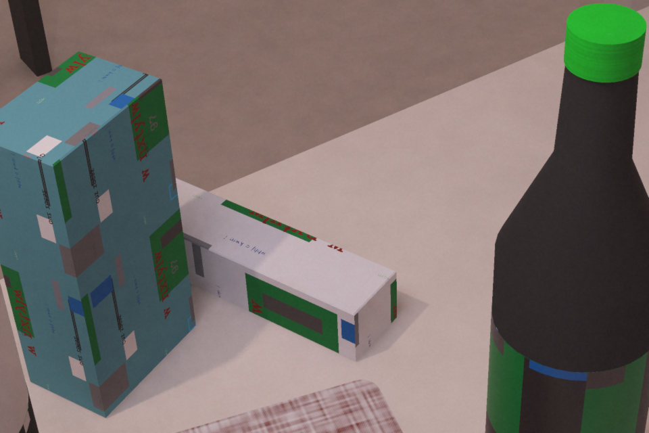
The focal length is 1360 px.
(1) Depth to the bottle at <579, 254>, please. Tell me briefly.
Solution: Roughly 22in.
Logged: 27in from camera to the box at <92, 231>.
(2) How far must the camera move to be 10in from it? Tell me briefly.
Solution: That would be 17in.
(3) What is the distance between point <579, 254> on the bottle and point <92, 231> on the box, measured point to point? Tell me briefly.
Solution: 10.3in
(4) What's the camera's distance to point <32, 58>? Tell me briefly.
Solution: That's 102.9in.
